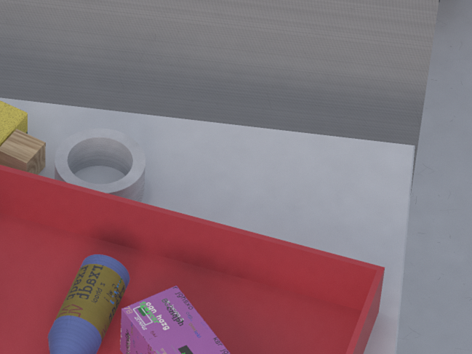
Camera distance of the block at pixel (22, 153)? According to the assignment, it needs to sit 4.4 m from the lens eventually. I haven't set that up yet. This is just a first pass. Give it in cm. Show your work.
Physical size ≈ 5.3 cm
Edges: (2, 145), (45, 157)
Size in pixels = √((45 − 2)² + (157 − 145)²) = 45 px
Focal length ≈ 2720 px
Distance = focal length × physical size ÷ size in pixels = 2720 × 5.3 ÷ 45 = 320.4 cm
